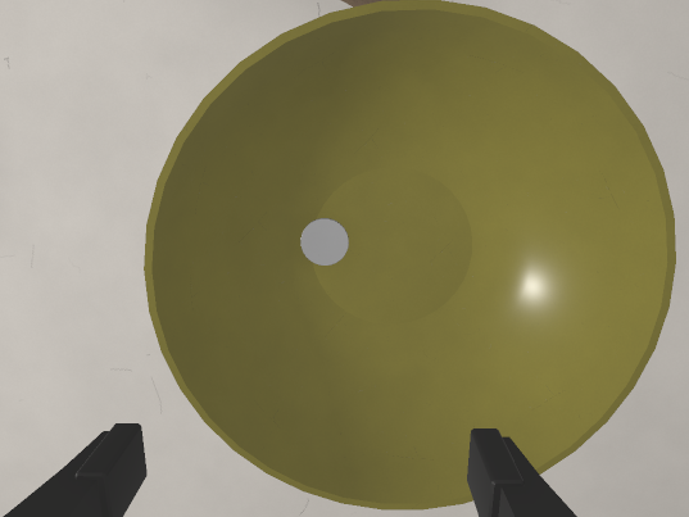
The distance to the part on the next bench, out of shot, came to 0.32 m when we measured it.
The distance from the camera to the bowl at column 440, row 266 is 0.25 m.
